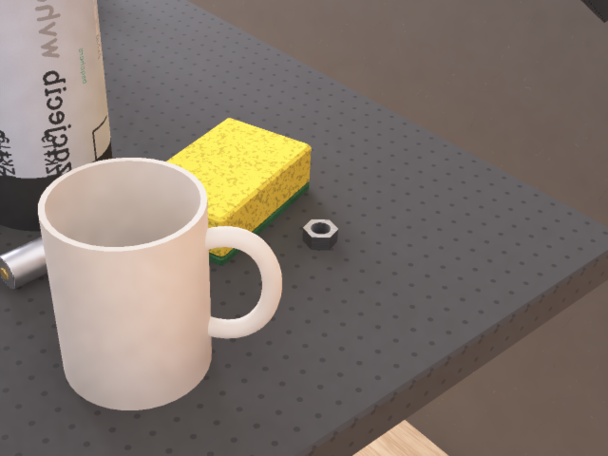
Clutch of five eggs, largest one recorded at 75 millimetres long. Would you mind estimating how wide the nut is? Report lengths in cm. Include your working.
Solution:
Depth ≈ 55.6 cm
Endpoints: (303, 235), (337, 235)
Size in pixels = 337 − 303 = 34 px
Focal length ≈ 890 px
Real size = depth × size in pixels ÷ focal length = 55.6 × 34 ÷ 890 = 2.1 cm
